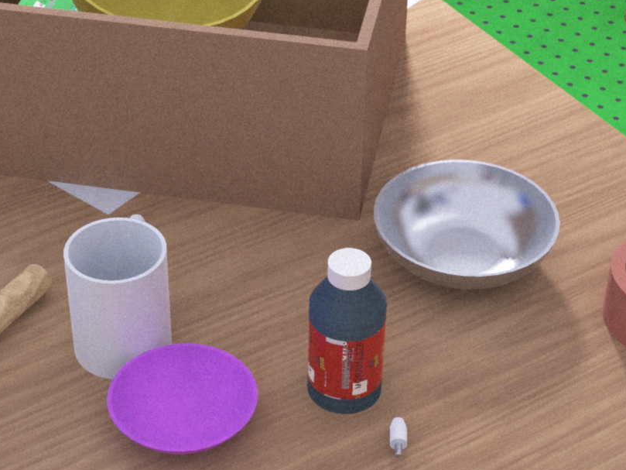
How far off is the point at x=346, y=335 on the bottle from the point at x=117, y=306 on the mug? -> 16.7 cm
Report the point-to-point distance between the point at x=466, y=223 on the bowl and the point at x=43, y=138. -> 36.6 cm
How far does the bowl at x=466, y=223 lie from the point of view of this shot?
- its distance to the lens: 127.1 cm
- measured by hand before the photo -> 127.1 cm
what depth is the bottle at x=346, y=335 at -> 105.5 cm
